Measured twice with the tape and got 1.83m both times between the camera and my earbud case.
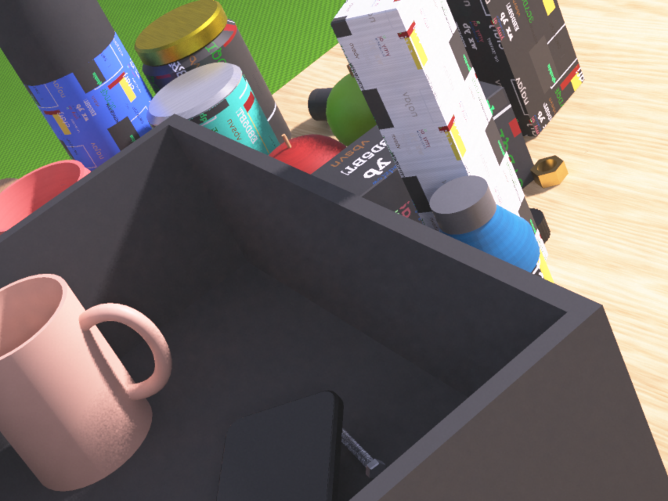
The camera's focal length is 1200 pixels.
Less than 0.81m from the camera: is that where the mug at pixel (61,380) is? yes
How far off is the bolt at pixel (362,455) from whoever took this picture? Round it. 0.62m
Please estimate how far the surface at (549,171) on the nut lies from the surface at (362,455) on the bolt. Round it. 0.24m
